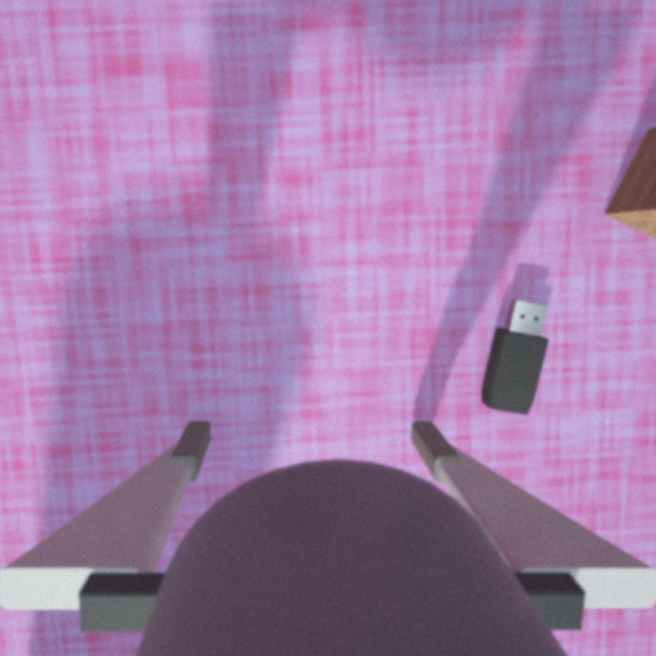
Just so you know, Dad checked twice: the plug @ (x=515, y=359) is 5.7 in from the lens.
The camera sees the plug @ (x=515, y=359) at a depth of 5.7 in.
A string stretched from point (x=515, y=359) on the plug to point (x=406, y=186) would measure 2.7 in.
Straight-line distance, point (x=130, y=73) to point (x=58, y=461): 5.4 in.
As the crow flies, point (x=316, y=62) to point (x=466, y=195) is 2.6 in.
